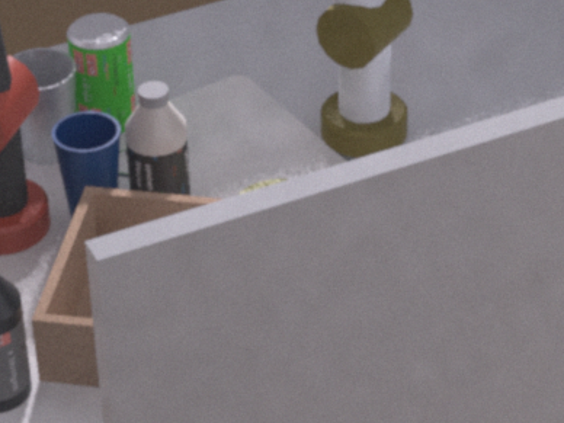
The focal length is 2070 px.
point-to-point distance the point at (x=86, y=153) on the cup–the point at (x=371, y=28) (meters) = 0.31
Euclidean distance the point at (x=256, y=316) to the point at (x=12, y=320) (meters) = 0.58
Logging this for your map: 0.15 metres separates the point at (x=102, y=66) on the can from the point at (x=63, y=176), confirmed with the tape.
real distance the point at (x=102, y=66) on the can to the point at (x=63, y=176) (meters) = 0.15
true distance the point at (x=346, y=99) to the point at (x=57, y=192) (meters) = 0.32
